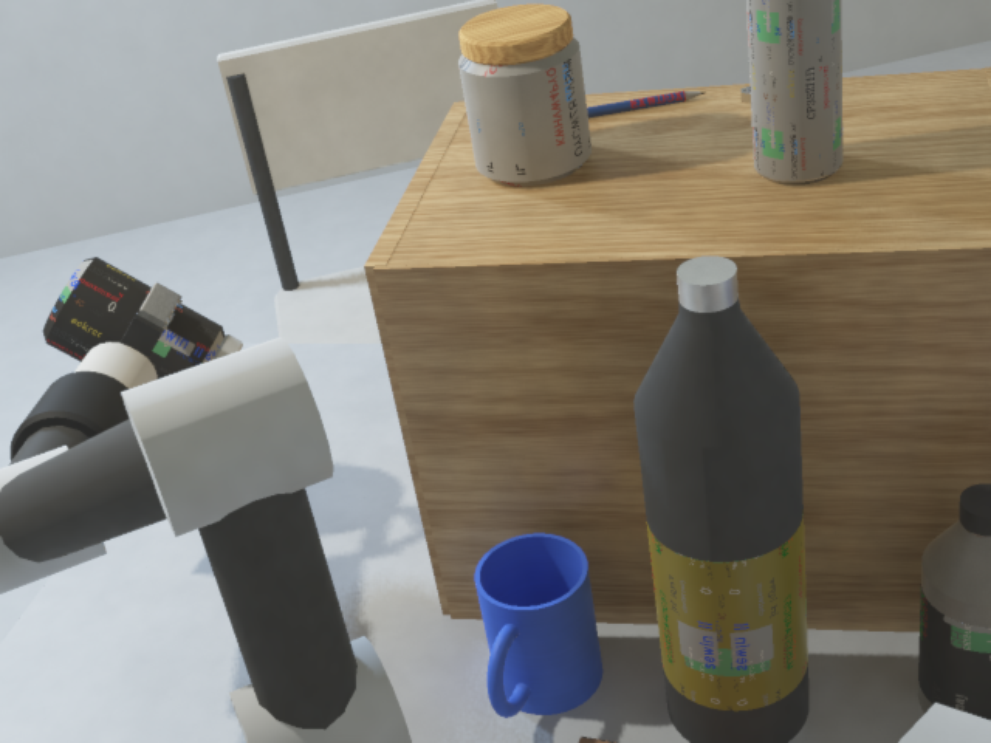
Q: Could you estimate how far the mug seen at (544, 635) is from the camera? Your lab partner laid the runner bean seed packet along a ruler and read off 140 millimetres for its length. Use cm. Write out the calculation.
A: Actual size: about 11.4 cm
Edge pixels: (528, 534), (549, 714)
Apparent size = sqrt((549 - 528)^2 + (714 - 534)^2) = 181 px
Focal length: about 1360 px
Depth = focal length * actual size / apparent size = 1360 * 11.4 / 181 = 85.7 cm
